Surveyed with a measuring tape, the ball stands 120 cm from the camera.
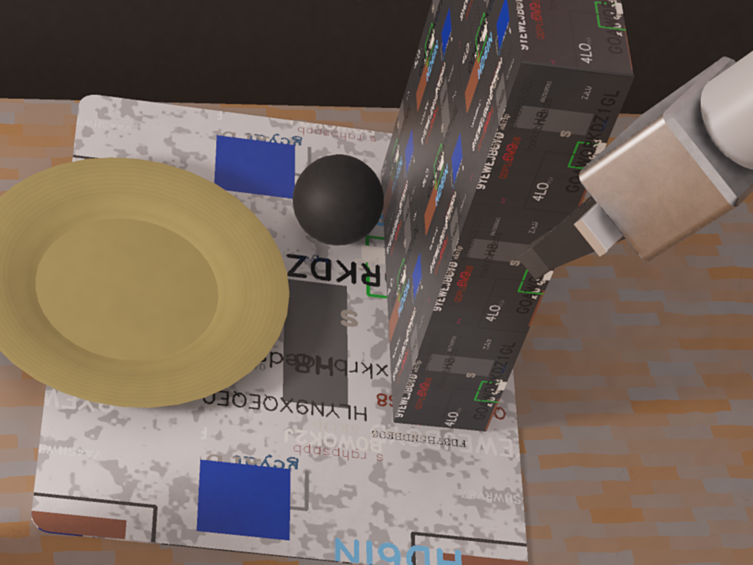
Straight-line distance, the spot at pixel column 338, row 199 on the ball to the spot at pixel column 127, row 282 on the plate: 13.7 cm.
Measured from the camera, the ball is 120 cm away.
